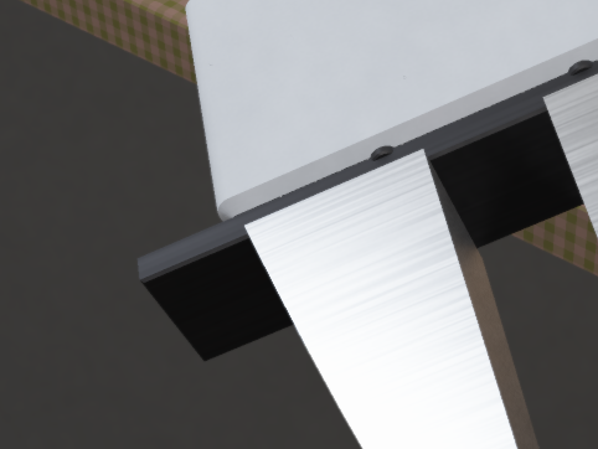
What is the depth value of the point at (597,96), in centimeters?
About 24.7cm.

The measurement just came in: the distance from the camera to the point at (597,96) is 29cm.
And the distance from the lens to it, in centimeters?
29cm.

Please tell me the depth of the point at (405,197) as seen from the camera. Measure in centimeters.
About 29.4cm.

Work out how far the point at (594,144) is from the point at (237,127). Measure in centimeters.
About 7.7cm.

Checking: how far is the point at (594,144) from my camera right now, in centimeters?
About 28.4cm.

